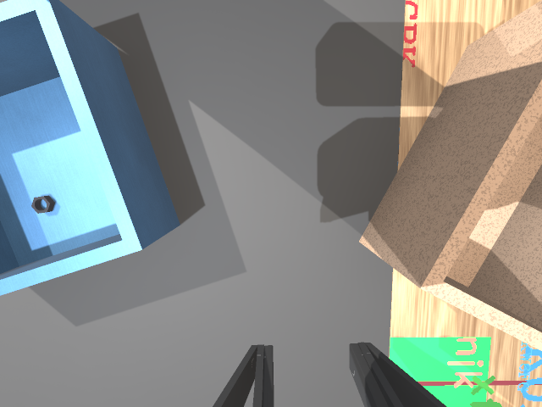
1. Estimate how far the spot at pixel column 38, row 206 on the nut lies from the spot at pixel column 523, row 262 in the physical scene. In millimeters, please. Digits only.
278
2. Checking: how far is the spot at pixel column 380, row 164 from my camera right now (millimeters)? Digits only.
198
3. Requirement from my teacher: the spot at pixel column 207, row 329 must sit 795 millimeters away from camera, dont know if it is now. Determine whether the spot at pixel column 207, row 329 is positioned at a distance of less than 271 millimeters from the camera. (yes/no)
yes
